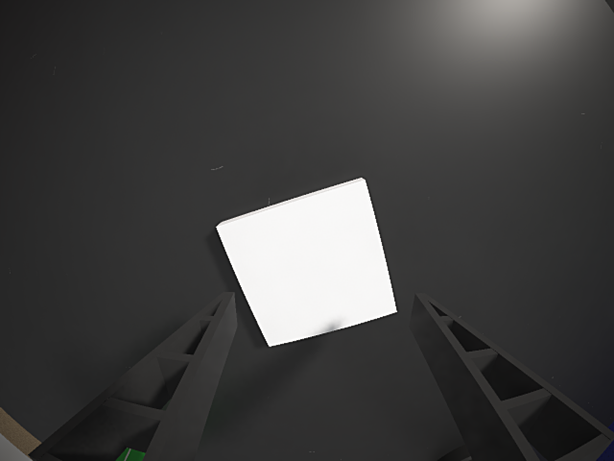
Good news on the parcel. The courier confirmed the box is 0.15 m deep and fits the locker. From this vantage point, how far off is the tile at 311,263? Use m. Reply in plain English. 0.157 m, roughly.
